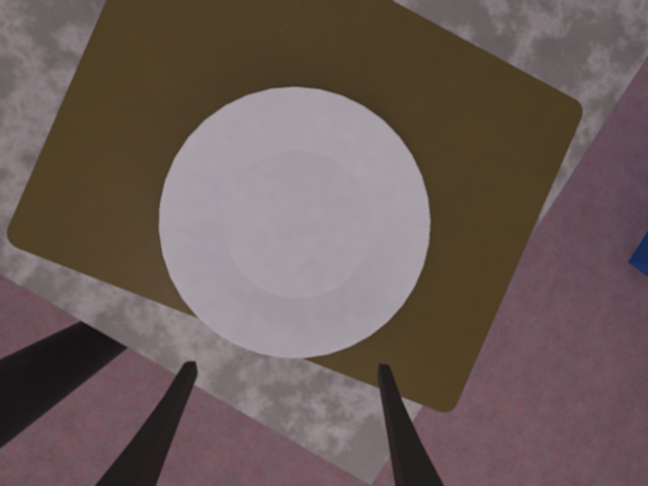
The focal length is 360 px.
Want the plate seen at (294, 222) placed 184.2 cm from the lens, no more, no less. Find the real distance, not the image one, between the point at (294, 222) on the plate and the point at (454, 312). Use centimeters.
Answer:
20.6 cm.
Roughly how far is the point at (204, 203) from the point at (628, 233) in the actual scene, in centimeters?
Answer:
154.9 cm.
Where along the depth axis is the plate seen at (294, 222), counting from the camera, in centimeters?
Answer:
37.2 cm.
